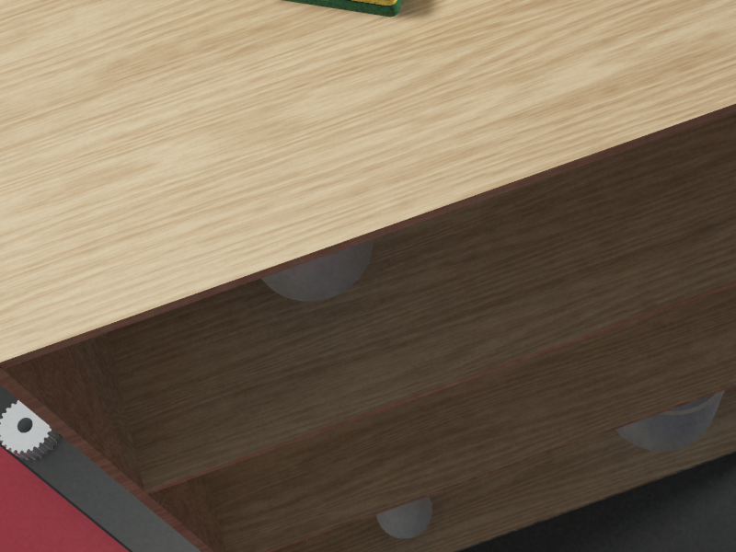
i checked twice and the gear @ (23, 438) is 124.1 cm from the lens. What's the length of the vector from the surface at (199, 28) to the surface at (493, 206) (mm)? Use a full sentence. A straight line from the surface at (199, 28) to the surface at (493, 206) would be 267 mm long.
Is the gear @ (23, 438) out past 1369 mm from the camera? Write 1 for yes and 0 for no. 0
